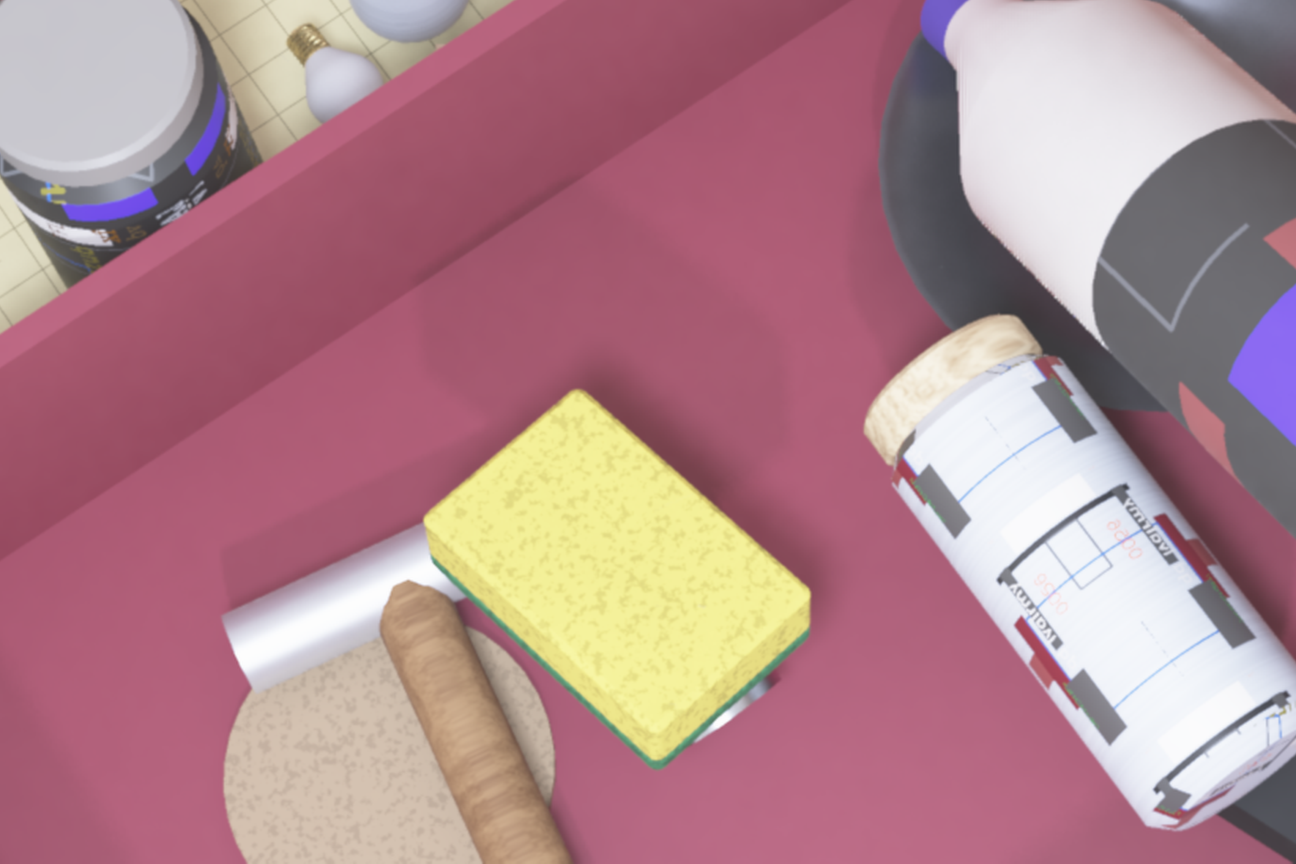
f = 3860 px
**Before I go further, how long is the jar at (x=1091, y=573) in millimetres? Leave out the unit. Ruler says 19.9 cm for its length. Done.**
199

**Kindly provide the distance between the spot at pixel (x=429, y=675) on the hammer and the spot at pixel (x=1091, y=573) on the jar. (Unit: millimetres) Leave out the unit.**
266

